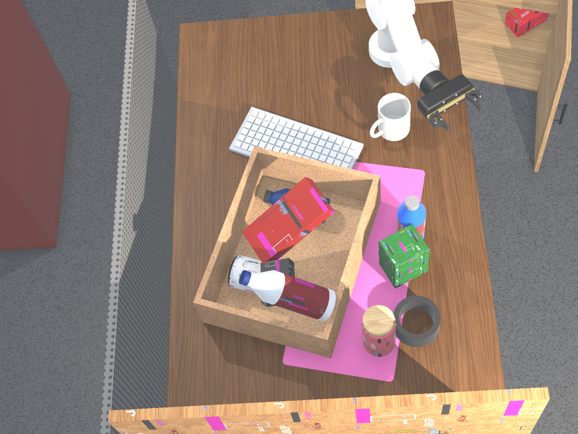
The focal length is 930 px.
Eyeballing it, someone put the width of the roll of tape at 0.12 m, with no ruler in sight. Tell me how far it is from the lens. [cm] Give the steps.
True size ~ 9.3 cm
Opposite edges: (395, 321), (439, 321)
Apparent size = 439 - 395 = 44 px
Depth = focal length * true size / apparent size = 930 * 9.3 / 44 = 196.6 cm
